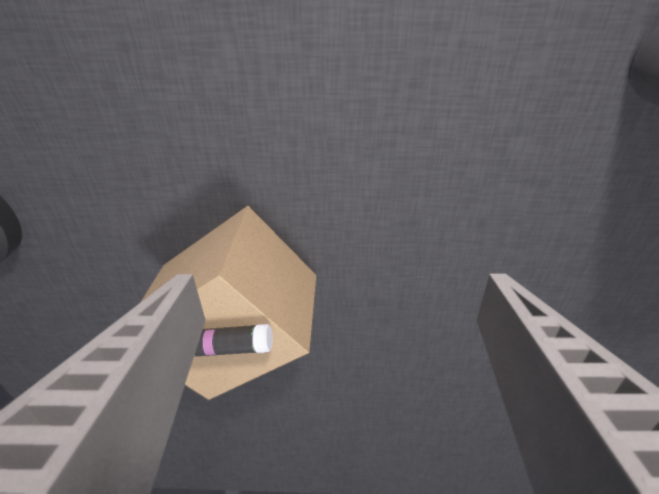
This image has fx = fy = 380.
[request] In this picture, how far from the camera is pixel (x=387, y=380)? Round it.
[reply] 43 cm.
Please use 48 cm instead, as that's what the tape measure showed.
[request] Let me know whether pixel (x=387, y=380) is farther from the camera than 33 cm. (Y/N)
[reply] Y.
